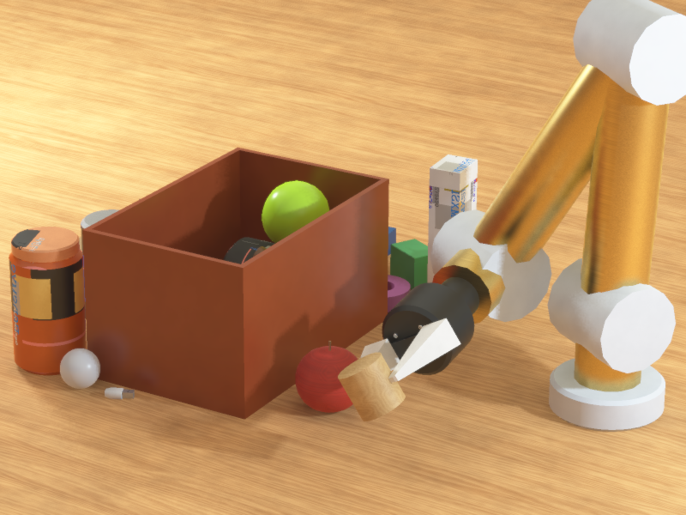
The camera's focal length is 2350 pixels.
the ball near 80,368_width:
4 cm
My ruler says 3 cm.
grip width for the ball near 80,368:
3 cm
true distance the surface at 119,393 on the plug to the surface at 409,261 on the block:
32 cm
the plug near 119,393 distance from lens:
179 cm
